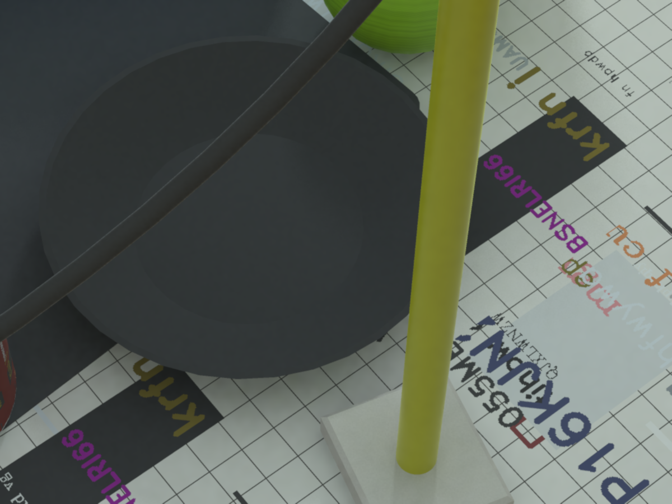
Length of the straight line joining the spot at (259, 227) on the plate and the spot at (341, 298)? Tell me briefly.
~0.049m

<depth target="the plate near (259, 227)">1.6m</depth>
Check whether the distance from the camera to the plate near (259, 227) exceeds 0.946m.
yes

